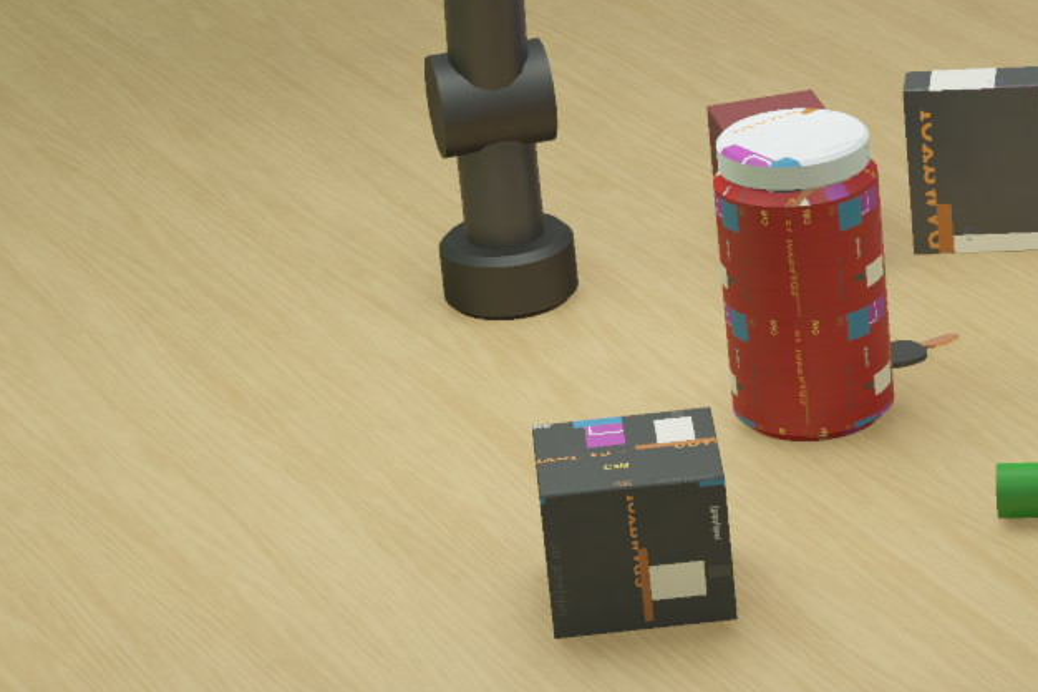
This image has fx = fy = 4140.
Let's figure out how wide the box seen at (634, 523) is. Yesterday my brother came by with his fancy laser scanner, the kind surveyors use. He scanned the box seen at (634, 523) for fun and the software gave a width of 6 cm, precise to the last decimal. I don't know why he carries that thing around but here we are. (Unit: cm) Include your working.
Actual size = 6.0 cm, as given
No estimate is needed, so the answer is 6.0 cm.
